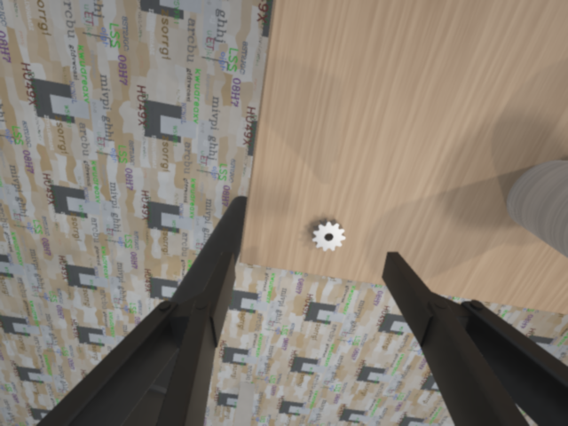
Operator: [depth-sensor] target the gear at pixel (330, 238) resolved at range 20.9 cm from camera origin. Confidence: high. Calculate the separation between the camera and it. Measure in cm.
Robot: 20.9 centimeters
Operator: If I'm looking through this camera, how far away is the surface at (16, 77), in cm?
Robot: about 73.2 centimeters
